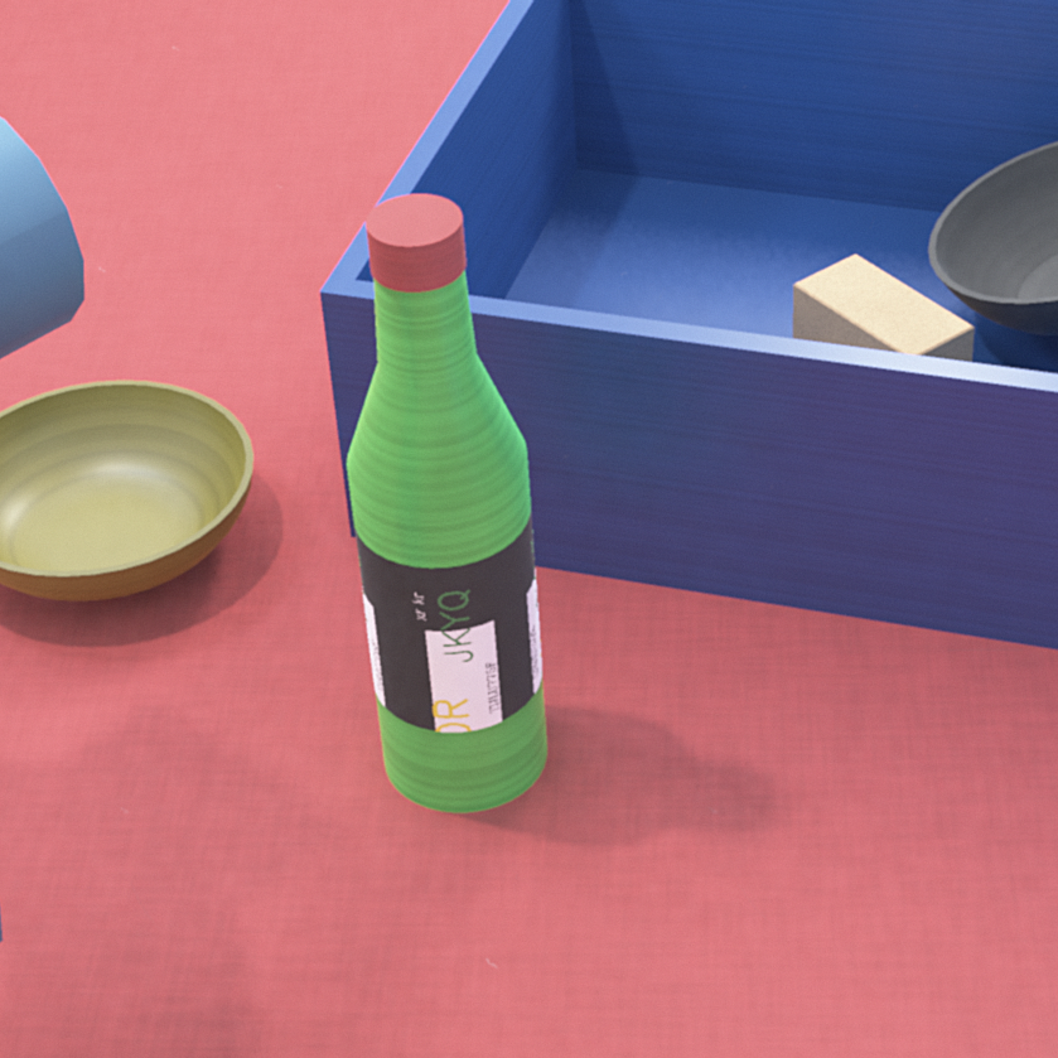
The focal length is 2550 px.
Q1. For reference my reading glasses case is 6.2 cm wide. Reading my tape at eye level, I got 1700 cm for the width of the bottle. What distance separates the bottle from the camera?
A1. About 83.2 cm.

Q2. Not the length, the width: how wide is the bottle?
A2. I think there's been a mix-up: it looks like 5.8 cm, not 1700 cm.

